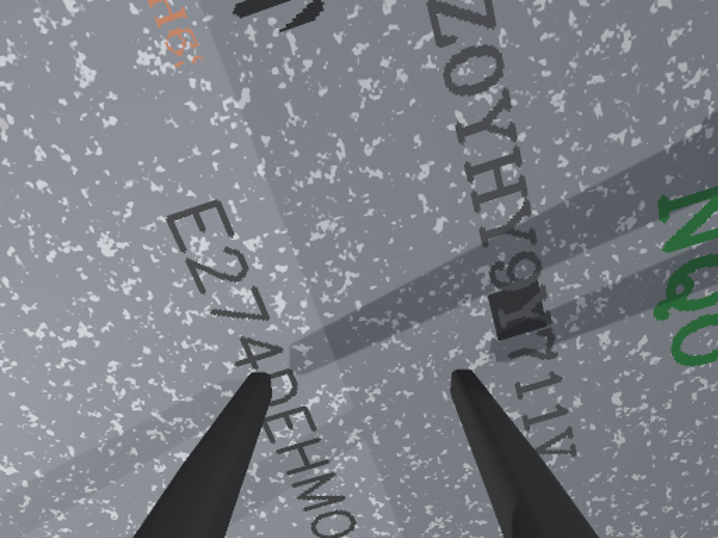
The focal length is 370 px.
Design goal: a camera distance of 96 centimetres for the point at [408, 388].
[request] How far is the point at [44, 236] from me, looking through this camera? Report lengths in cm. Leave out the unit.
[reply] 10.3
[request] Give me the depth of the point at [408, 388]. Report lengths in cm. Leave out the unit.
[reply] 12.1
